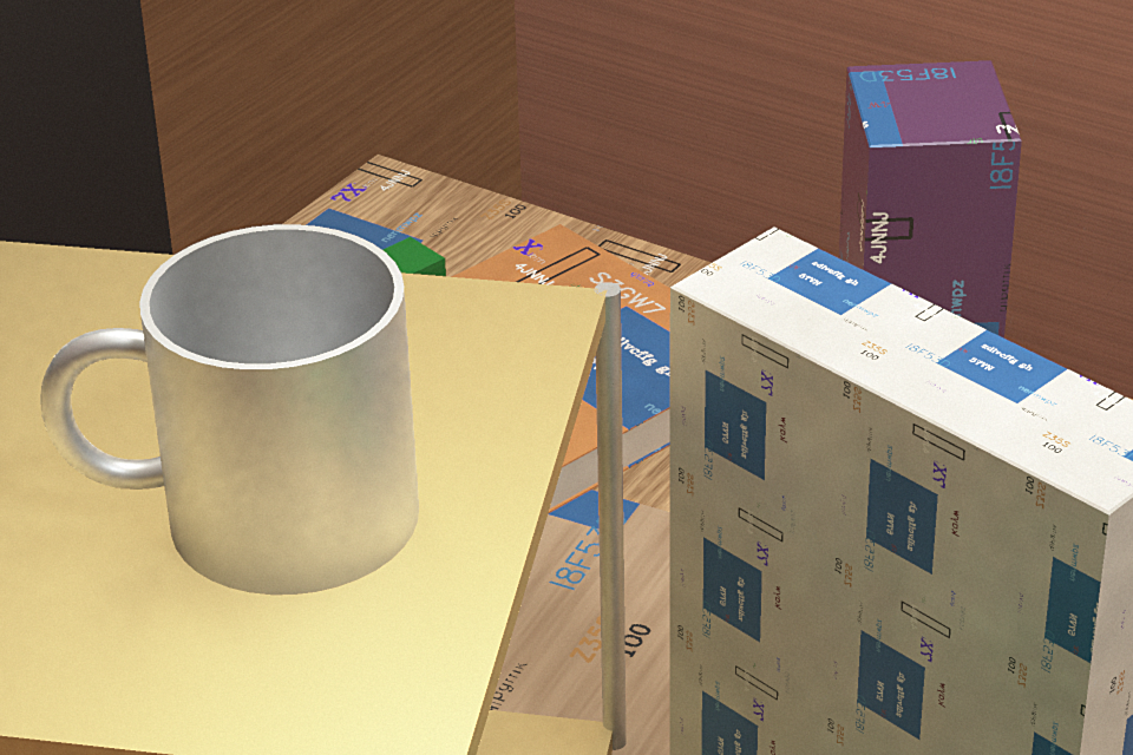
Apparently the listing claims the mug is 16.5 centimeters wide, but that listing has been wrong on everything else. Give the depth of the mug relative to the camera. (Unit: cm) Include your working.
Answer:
True size ~ 12.0 cm
Edges: (45, 426), (411, 401)
Size in pixels = sqrt((411 - 45)**2 + (426 - 401)**2) = 367 px
Focal length ~ 2640 px
Depth = focal length * true size / size in pixels = 2640 * 12.0 / 367 = 86.3 cm
